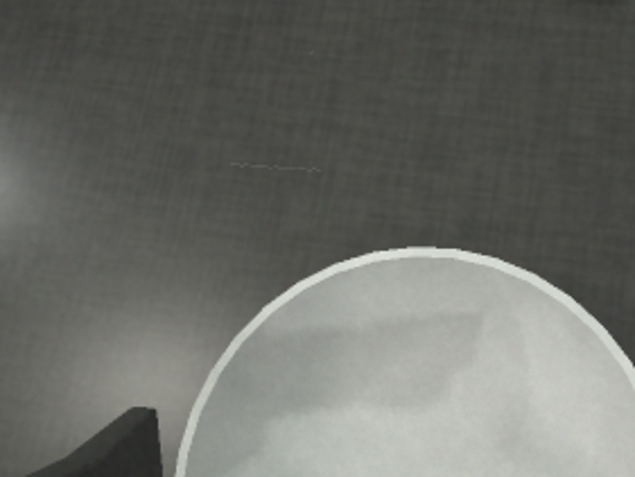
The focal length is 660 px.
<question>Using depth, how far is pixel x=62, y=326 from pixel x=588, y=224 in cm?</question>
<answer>22 centimeters</answer>
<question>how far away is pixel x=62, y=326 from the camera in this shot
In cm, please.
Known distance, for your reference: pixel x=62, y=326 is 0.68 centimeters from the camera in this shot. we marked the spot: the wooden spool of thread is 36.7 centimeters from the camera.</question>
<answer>About 30.4 centimeters, going by the photo. Is 0.68 centimeters a typo?</answer>
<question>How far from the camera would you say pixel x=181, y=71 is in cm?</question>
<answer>31.7 centimeters</answer>
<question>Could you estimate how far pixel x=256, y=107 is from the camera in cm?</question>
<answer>30.1 centimeters</answer>
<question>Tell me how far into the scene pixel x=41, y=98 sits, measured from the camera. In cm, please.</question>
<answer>33.5 centimeters</answer>
